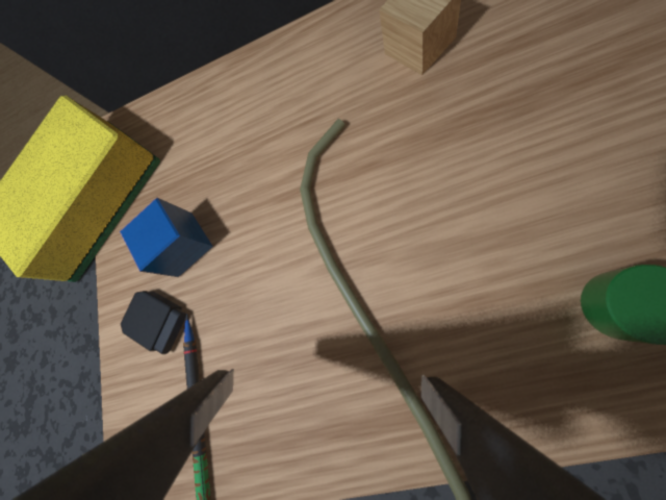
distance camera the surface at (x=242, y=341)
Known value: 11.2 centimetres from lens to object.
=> 11.2 centimetres.
